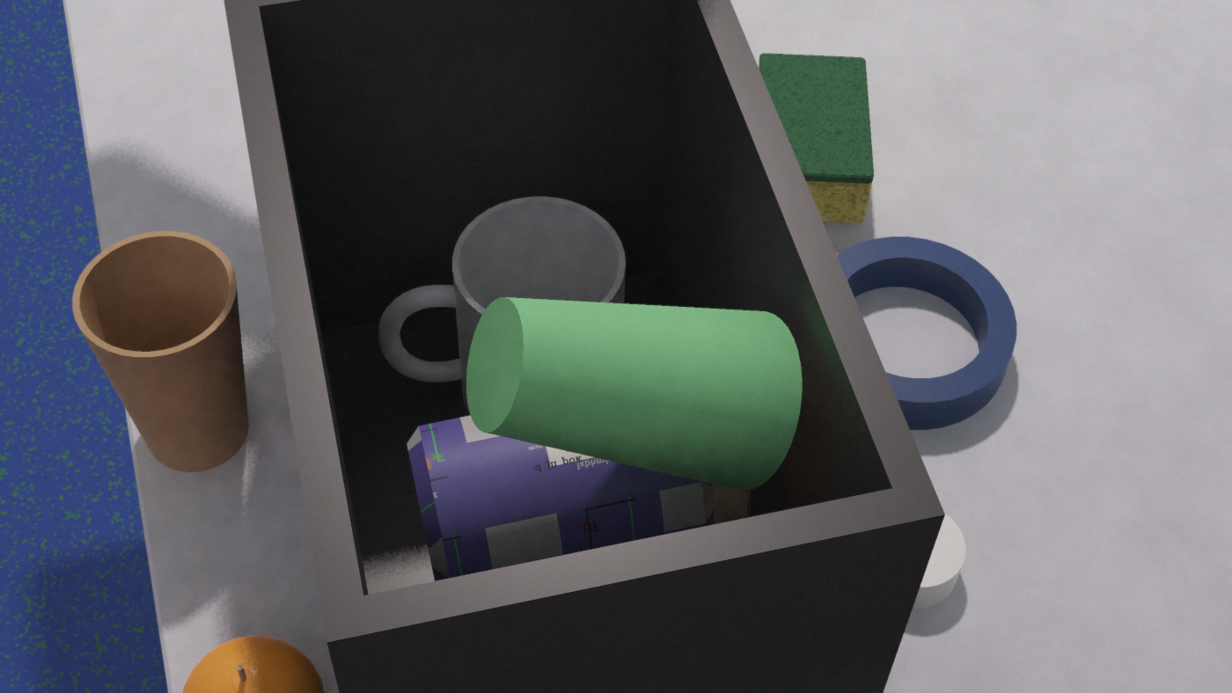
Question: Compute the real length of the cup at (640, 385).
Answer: 119 mm

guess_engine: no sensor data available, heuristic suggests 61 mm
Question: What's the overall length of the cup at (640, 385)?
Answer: 119 mm

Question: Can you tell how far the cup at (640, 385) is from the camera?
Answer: 588 mm

